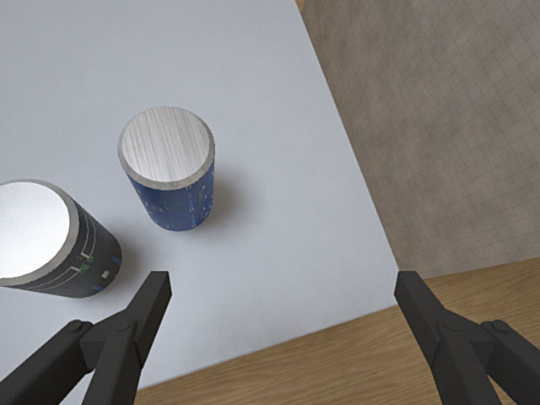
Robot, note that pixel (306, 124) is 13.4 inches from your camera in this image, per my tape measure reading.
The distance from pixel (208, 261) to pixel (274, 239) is 2.4 inches.
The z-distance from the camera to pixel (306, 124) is 13.4 inches.
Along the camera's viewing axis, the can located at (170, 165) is 7.5 inches out.
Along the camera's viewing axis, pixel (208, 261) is 10.9 inches out.
